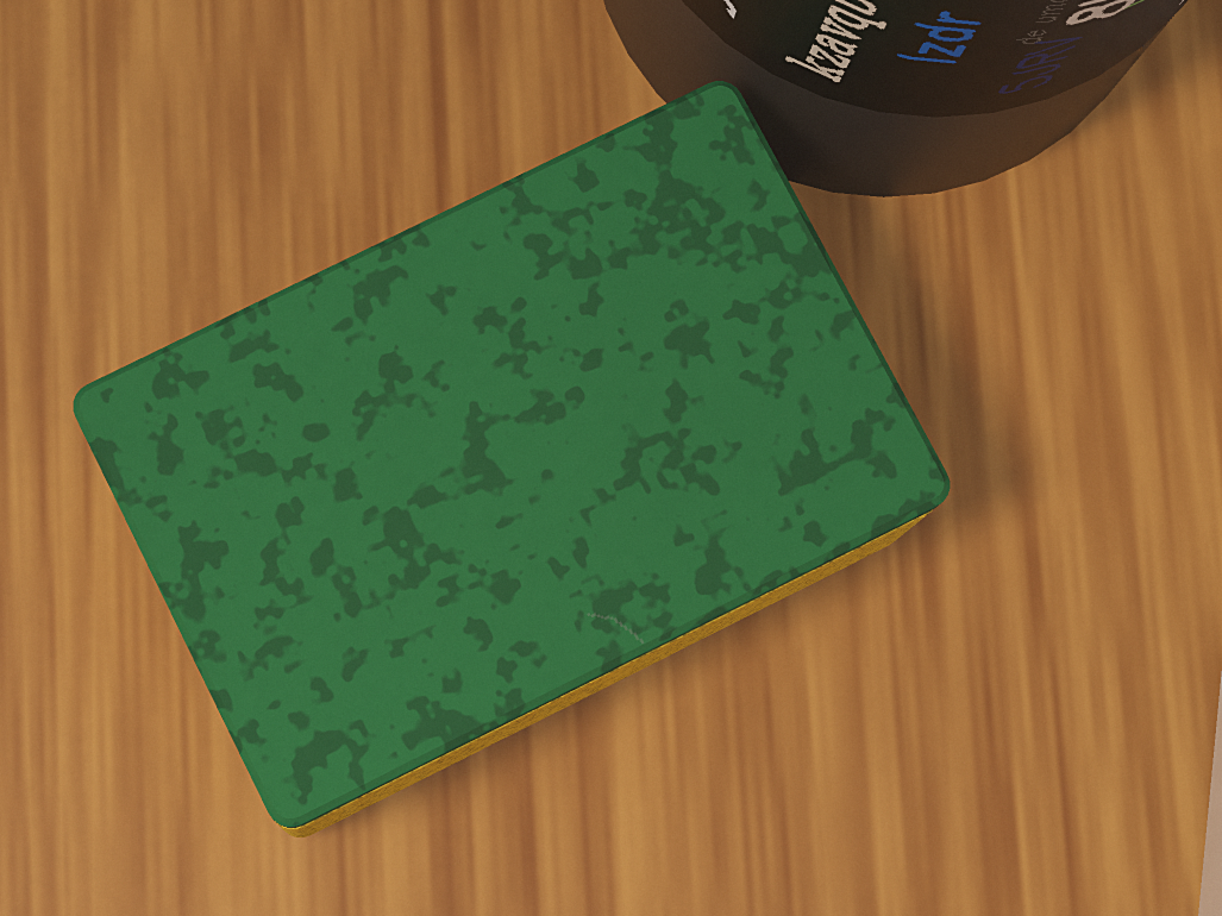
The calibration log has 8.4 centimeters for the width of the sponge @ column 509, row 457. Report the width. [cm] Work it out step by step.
True size = 8.4 cm (given)
Answer: 8.4 cm
